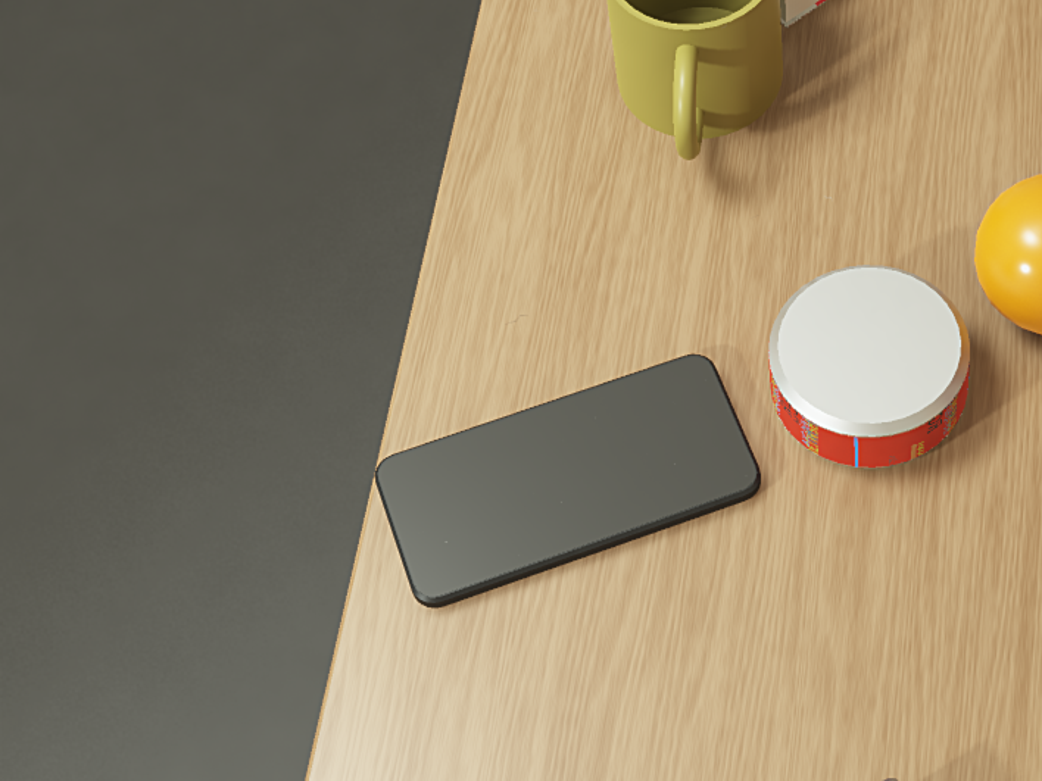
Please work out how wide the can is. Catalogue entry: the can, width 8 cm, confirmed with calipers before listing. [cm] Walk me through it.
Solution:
True size = 8.0 cm (given)
Answer: 8.0 cm
